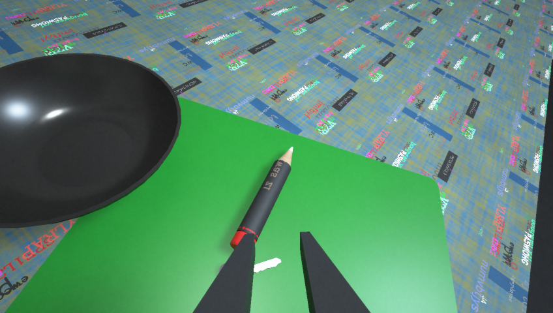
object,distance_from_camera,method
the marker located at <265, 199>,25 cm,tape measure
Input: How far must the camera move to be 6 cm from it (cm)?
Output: 19
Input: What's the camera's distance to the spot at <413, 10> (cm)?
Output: 64.6
